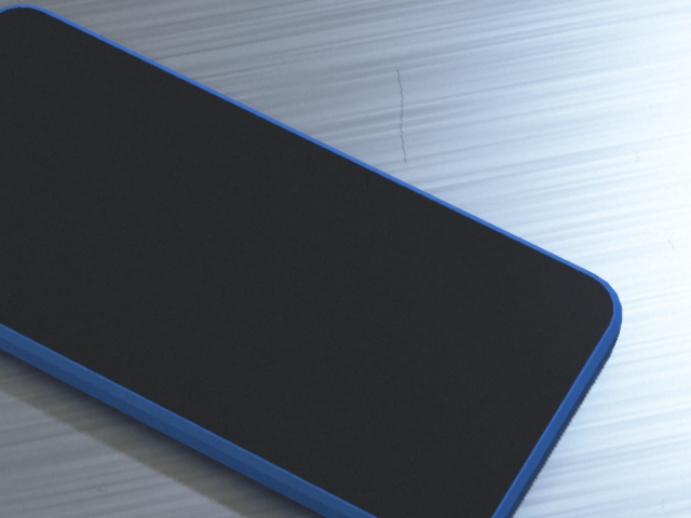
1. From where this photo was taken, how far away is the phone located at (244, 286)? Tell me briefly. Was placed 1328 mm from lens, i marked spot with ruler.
1328 mm, as you mentioned.
